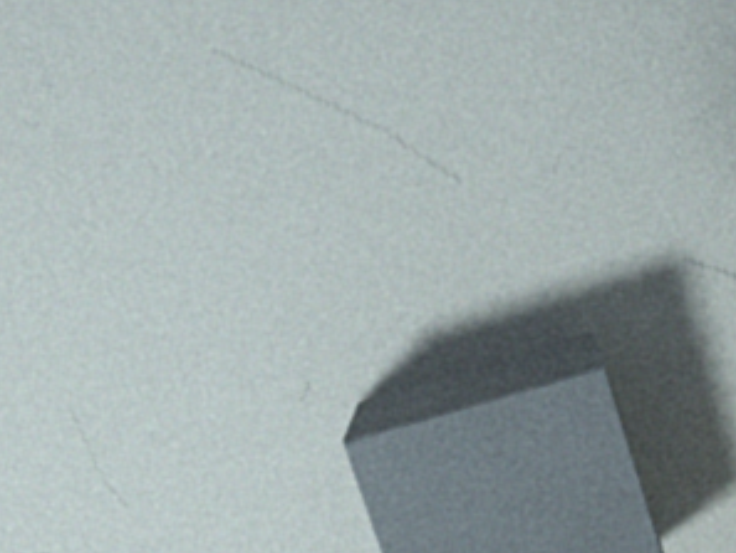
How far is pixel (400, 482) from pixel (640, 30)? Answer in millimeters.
89mm

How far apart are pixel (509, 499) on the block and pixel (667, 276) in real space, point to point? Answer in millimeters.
52mm

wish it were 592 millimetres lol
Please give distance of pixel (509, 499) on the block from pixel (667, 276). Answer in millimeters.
52mm

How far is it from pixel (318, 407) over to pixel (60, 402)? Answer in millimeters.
53mm

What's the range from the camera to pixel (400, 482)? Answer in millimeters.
206mm

